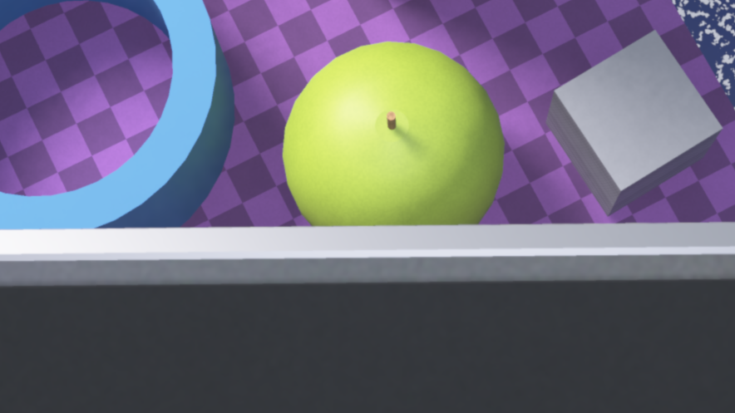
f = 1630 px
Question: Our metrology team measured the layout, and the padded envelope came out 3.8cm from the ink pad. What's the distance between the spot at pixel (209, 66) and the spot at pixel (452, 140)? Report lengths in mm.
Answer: The 3D distance between the spot at pixel (209, 66) and the spot at pixel (452, 140) comes to 75 mm.

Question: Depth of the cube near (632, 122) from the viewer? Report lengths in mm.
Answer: In camera coordinates, the cube near (632, 122) has a depth of 477 mm.

